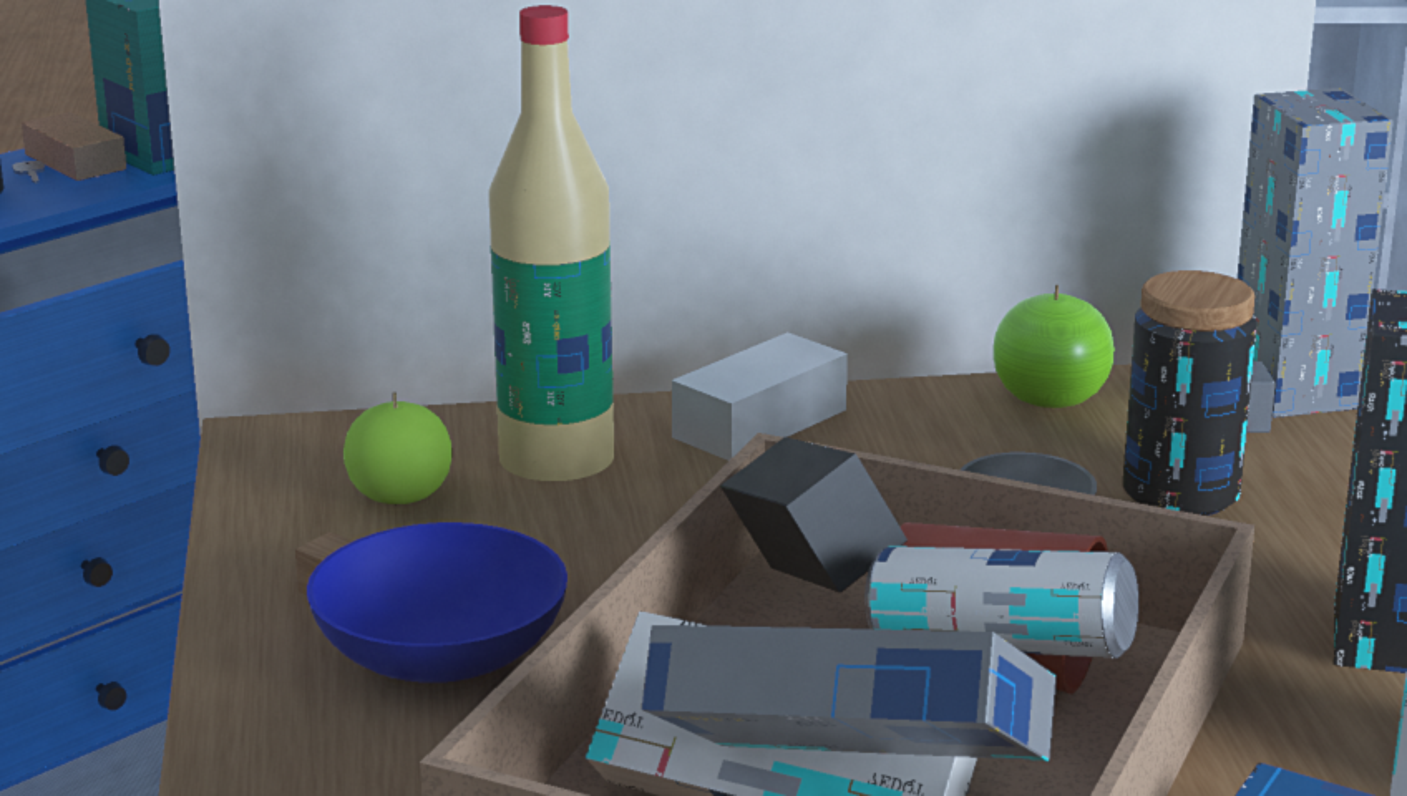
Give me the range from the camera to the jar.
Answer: 1.48m from the camera.
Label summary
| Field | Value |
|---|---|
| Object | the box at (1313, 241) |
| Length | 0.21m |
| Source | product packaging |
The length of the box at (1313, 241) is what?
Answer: 0.21m, as you mentioned.
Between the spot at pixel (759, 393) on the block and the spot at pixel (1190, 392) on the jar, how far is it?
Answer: It comes to 0.27m.
